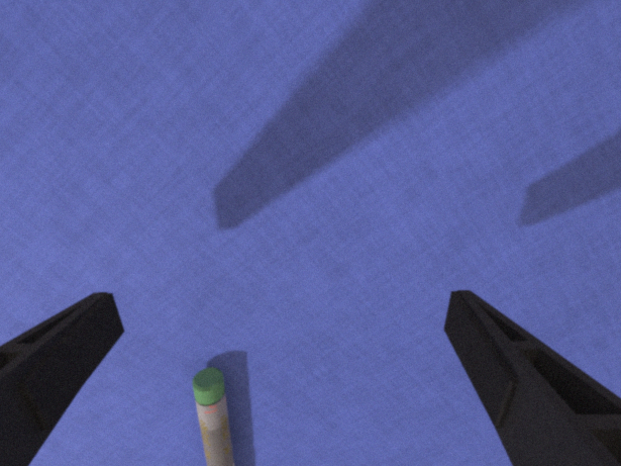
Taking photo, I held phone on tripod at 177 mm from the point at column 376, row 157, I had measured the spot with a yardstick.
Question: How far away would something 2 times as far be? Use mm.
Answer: 354

